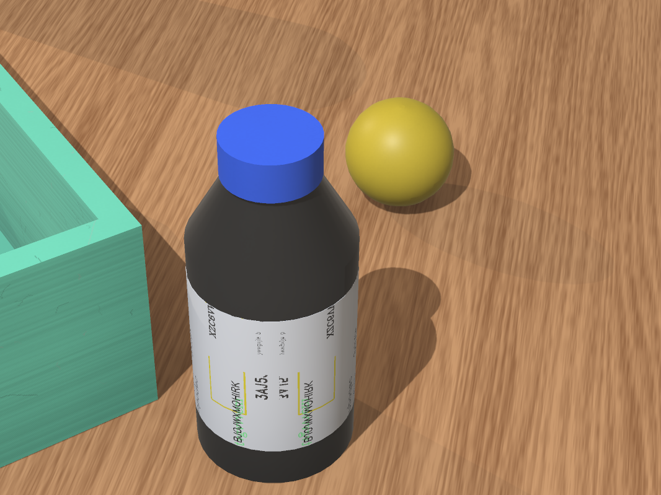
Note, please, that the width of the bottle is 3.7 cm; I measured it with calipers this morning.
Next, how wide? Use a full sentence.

The physical width of the bottle comes out to 3.7 cm.

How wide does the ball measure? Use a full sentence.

Edge to edge, the ball spans 3.1 cm.

